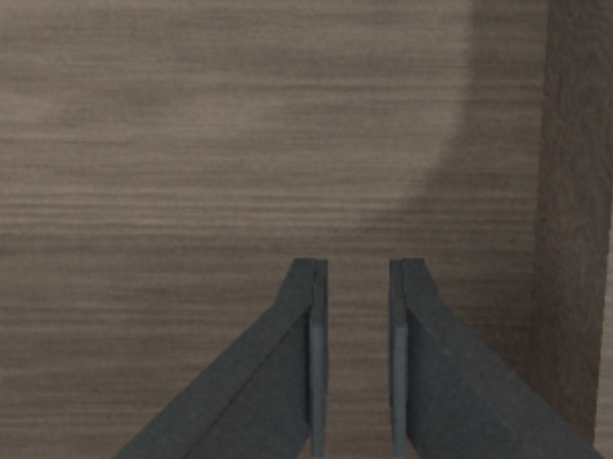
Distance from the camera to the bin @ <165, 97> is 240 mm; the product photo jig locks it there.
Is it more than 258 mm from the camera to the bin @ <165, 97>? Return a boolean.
False
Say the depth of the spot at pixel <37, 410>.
~269 mm.
